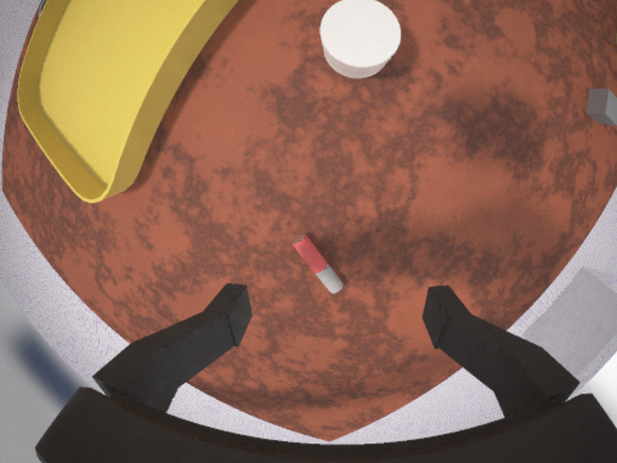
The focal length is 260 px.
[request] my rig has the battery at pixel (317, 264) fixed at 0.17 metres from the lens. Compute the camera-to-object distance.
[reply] No need to estimate: it's 0.17 metres.
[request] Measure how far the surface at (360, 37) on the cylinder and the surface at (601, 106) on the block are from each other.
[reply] It comes to 0.2 metres.
